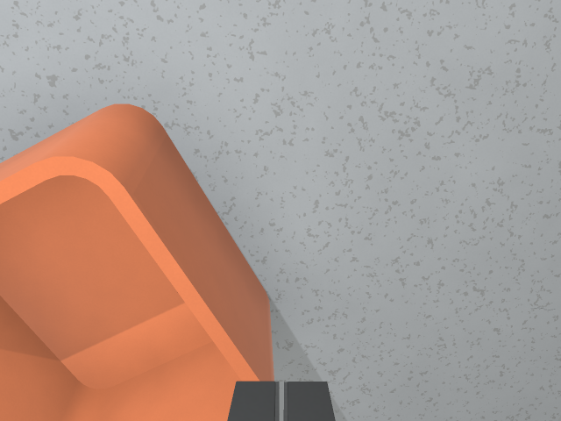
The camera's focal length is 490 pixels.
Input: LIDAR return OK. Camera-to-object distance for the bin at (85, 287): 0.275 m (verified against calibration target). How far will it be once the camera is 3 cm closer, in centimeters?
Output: It works out to 24.5 cm.
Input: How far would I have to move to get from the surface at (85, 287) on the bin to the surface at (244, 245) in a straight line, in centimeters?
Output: The distance from the surface at (85, 287) on the bin to the surface at (244, 245) is 9.2 cm.
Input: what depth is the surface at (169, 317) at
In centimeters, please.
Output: The range from the camera to the surface at (169, 317) is 28.7 cm.
